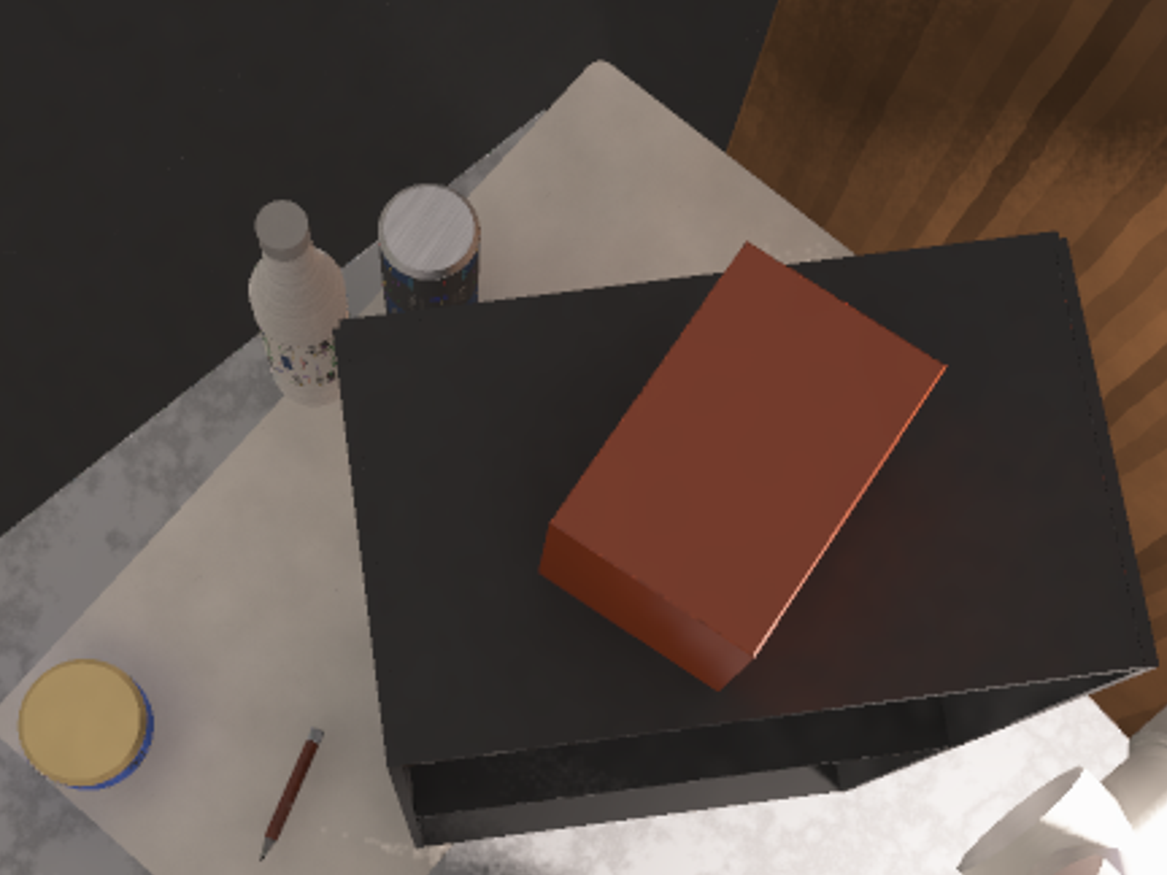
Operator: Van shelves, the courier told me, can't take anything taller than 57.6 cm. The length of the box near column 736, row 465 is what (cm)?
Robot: 13.5
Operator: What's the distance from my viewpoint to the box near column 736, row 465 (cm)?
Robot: 55.7
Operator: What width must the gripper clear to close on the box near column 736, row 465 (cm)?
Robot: 8
